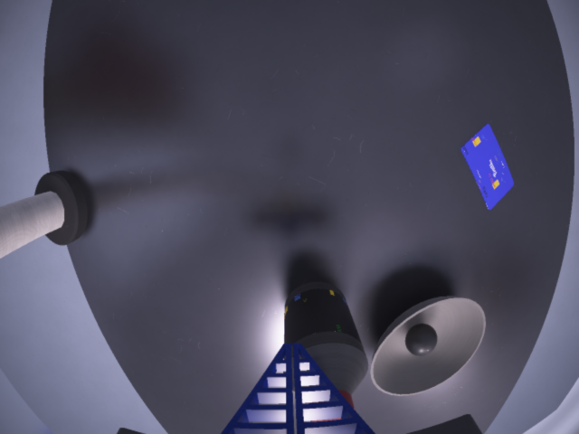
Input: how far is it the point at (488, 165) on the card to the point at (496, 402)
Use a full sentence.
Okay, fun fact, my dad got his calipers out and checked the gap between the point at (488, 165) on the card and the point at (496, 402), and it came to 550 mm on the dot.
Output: Going straight from the point at (488, 165) on the card to the point at (496, 402) covers 550 mm.
